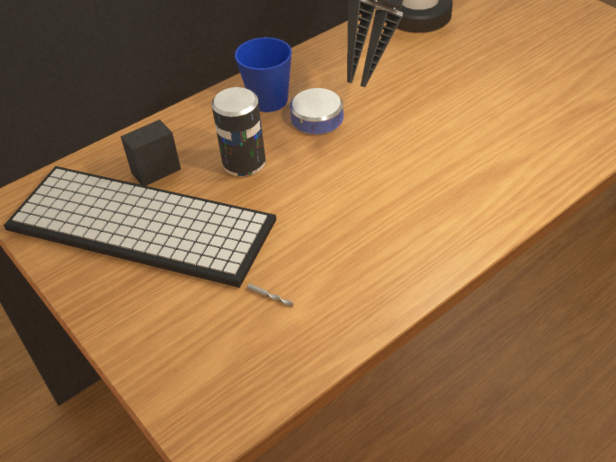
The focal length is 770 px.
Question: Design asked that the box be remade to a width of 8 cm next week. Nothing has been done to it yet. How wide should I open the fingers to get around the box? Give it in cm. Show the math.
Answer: Depth: about 111.7 cm
Opposite edges: (129, 162), (174, 143)
Size in pixels = sqrt((174 - 129)^2 + (162 - 143)^2) = 49 px
True size = depth * size in pixels / focal length = 111.7 * 49 / 770 = 7.1 cm
